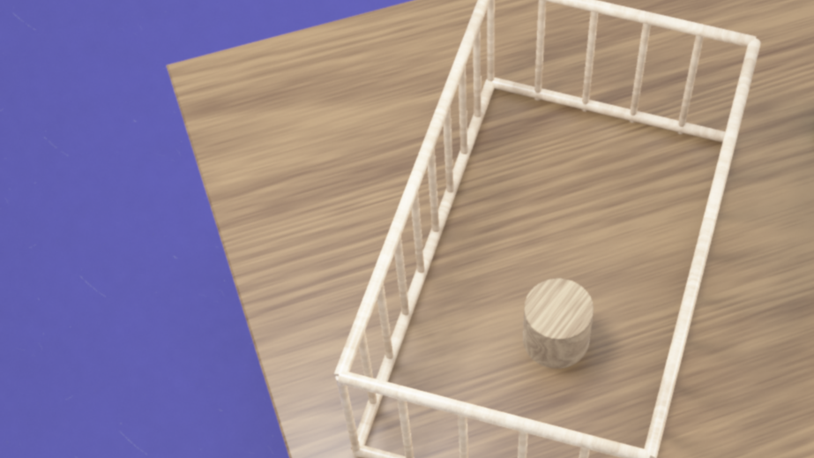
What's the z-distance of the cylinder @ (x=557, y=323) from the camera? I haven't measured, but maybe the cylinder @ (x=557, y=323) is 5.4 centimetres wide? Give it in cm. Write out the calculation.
Physical size ≈ 5.7 cm
Endpoints: (524, 322), (591, 325)
Size in the image = sqrt((591 - 524)^2 + (325 - 322)^2) = 67 px
Focal length ≈ 1340 px
Distance = focal length * physical size / size in the image = 1340 * 5.7 / 67 = 114.0 cm
